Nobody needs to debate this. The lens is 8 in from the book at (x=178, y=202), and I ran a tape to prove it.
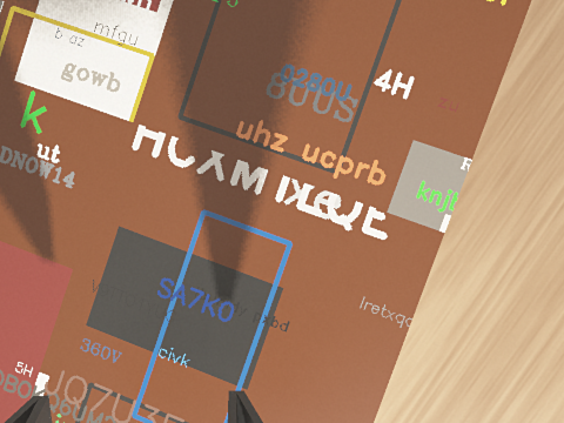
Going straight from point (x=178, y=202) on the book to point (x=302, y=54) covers 2.1 in.
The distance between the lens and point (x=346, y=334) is 7.8 in.
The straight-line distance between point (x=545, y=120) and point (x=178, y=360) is 5.1 in.
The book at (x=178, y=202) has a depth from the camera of 8 in.
